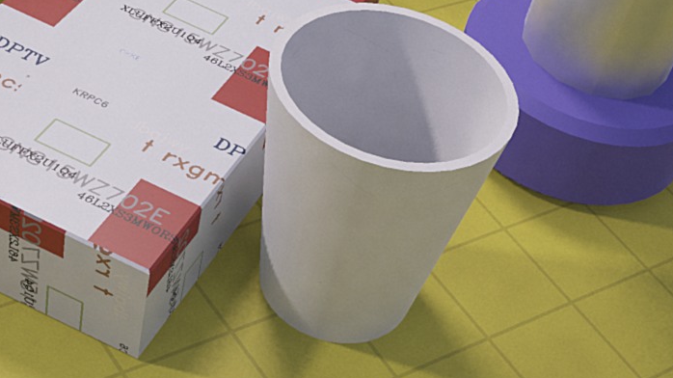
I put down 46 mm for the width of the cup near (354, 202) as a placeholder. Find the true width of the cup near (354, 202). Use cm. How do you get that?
Depth: about 35.2 cm
Edges: (264, 169), (485, 179)
Apparent size = sqrt((485 - 264)^2 + (179 - 169)^2) = 221 px
Focal length: about 1330 px
True size = depth * apparent size / focal length = 35.2 * 221 / 1330 = 5.8 cm
